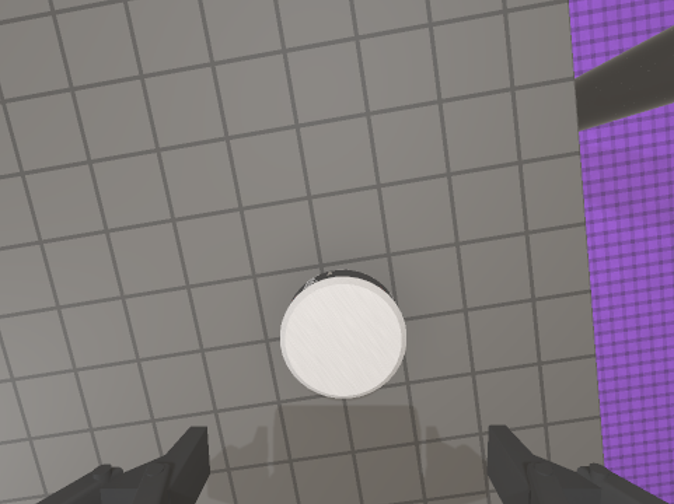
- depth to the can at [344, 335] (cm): 25
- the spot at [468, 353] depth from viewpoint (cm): 28.7
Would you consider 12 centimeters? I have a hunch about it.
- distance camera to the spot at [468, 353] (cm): 28.7
